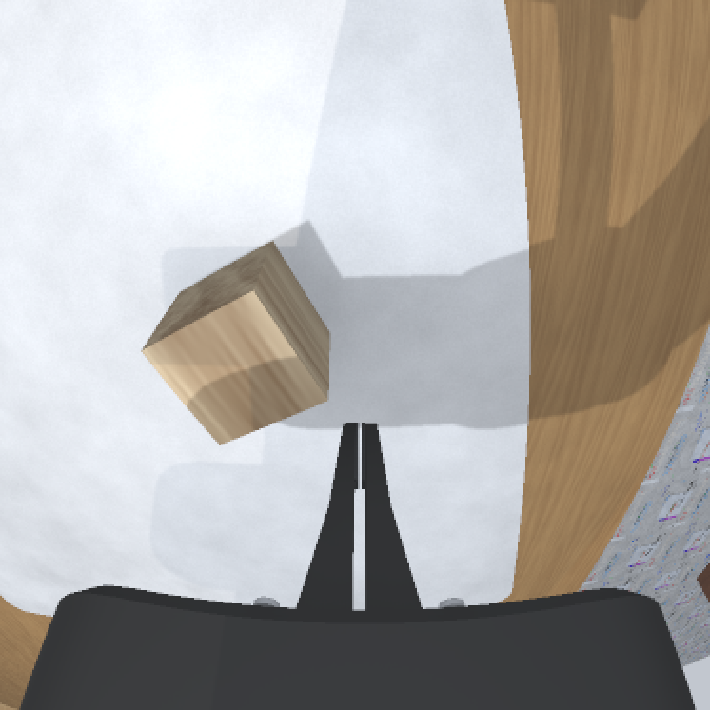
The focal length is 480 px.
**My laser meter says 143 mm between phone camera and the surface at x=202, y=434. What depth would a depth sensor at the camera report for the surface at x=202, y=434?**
143 mm.

